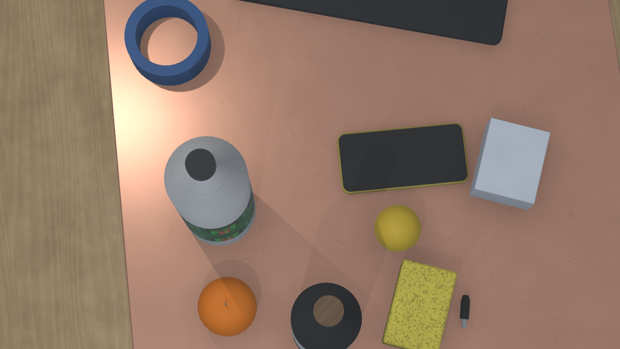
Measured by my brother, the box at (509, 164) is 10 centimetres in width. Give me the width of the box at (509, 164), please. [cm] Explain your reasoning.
Physical size = 10.0 cm (given)
Answer: 10.0 cm
